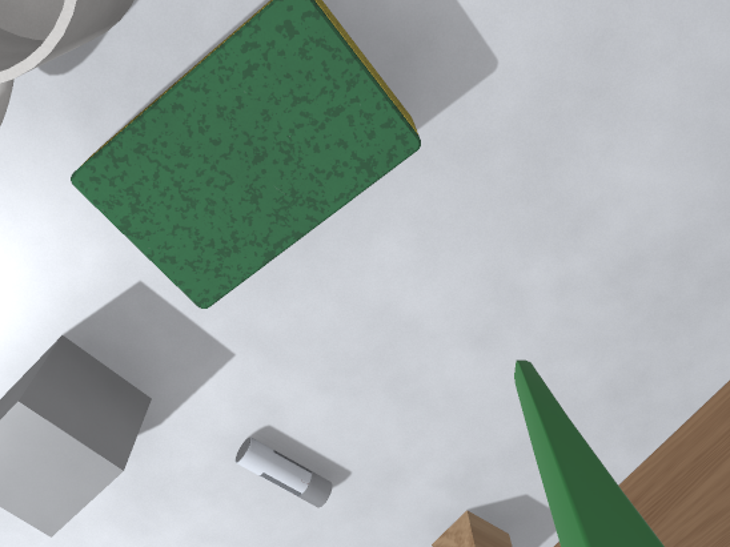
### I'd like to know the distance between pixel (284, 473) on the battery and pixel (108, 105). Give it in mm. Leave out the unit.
191

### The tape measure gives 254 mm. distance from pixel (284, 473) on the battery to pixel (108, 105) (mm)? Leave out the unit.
254

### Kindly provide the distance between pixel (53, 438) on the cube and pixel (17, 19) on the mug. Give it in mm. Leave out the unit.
220

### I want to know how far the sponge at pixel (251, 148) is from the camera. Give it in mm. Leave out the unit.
359

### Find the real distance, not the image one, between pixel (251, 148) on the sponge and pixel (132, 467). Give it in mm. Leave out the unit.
260

